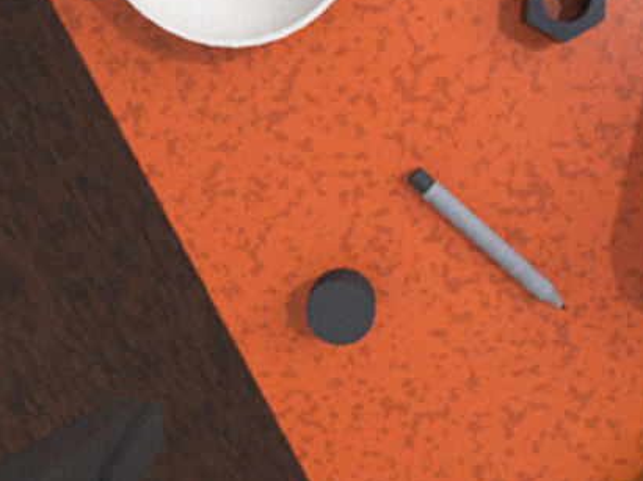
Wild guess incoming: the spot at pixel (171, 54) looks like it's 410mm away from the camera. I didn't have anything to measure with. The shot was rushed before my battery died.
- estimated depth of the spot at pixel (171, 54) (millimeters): 373
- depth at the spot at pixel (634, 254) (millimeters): 378
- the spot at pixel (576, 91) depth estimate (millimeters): 357
